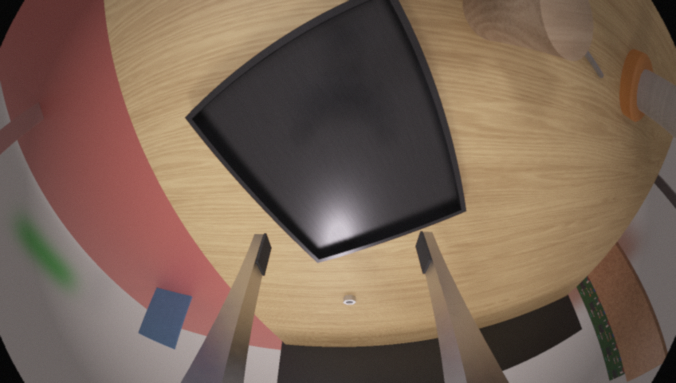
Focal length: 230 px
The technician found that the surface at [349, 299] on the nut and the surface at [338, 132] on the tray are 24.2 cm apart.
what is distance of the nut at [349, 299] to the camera The camera is 29.7 cm from the nut at [349, 299].
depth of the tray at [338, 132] It's 15.1 cm away.
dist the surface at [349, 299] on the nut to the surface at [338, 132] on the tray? 24.2 cm
